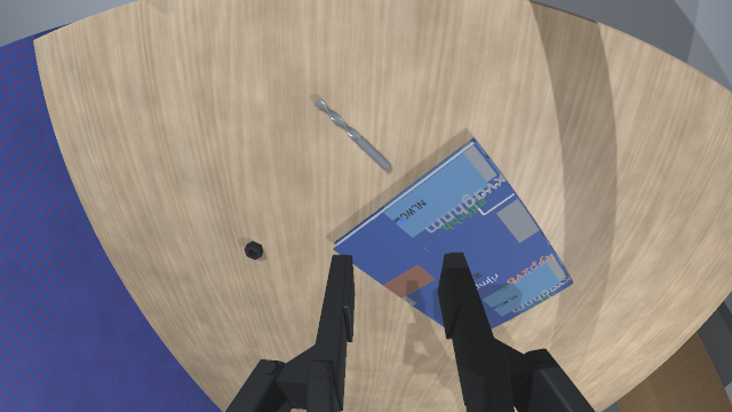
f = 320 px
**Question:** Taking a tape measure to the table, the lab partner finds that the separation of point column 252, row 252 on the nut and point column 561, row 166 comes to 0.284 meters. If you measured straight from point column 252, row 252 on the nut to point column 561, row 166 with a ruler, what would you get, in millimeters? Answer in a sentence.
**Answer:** The segment joining point column 252, row 252 on the nut and point column 561, row 166 has a length of 284 mm.

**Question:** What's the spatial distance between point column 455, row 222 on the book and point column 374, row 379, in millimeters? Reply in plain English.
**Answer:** Straight-line distance, point column 455, row 222 on the book to point column 374, row 379: 324 mm.

